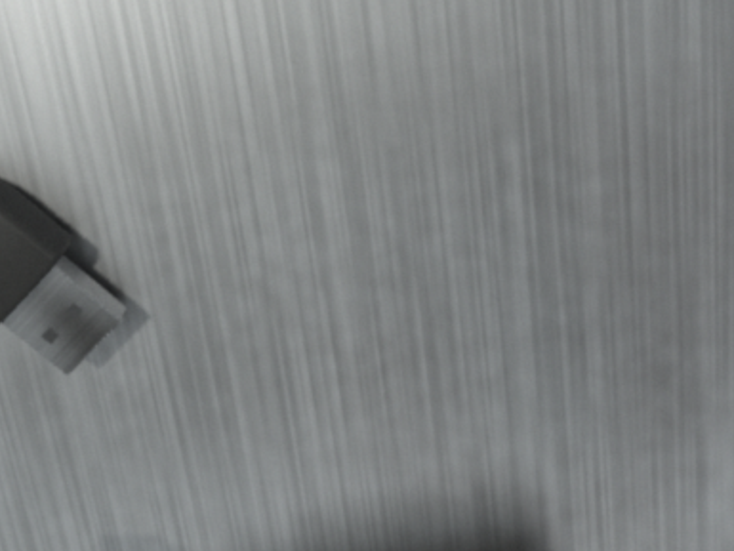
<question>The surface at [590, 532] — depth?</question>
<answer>In camera coordinates, the surface at [590, 532] has a depth of 16.3 cm.</answer>
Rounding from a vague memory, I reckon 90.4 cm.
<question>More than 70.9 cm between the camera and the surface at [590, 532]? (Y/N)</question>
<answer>N.</answer>
